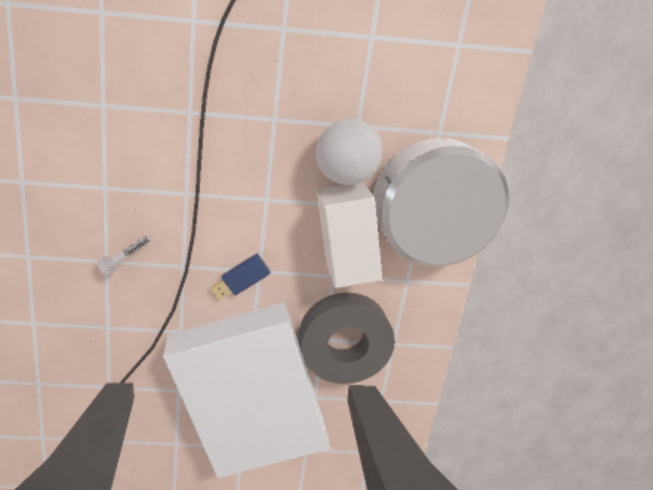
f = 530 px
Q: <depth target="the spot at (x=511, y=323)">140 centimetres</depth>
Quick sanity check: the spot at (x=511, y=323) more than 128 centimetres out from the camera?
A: yep
